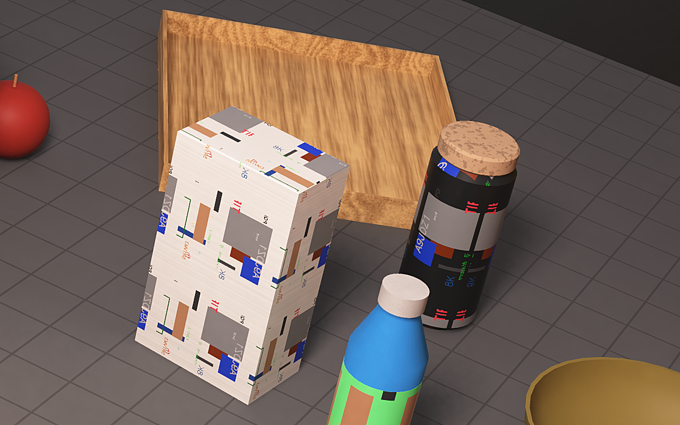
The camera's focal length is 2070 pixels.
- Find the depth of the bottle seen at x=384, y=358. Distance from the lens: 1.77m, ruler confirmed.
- 1.77m.
